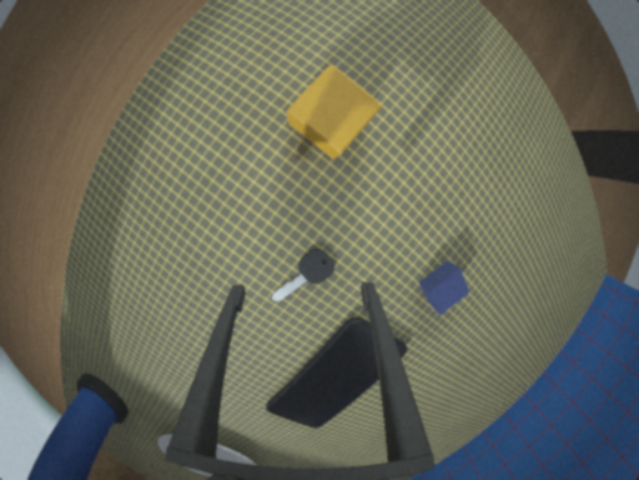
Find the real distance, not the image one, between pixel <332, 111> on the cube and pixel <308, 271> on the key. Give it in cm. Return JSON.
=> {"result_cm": 10.9}
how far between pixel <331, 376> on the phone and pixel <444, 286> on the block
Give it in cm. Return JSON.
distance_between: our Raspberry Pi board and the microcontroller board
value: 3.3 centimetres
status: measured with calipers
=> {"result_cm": 12.6}
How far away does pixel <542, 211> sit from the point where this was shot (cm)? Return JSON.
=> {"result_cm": 18.7}
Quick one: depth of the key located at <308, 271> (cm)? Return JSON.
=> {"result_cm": 17.8}
